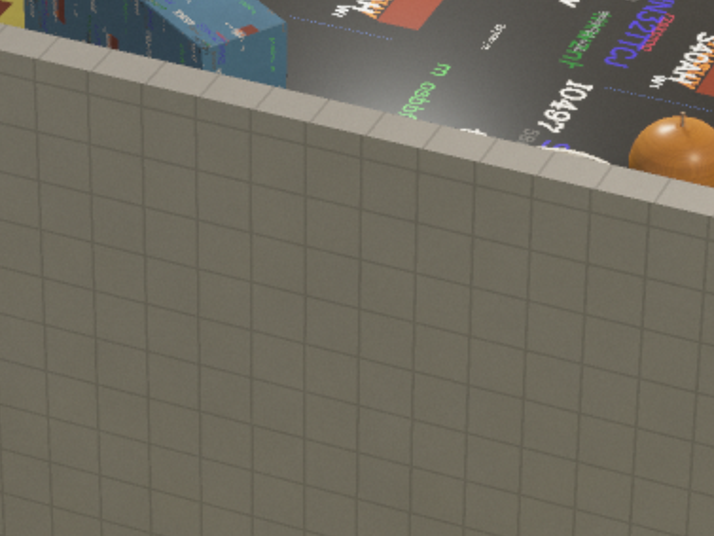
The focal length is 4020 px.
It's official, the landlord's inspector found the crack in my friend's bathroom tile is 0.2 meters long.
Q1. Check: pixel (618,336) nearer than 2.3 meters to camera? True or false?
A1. True

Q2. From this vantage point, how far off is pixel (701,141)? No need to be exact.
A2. About 2.5 meters

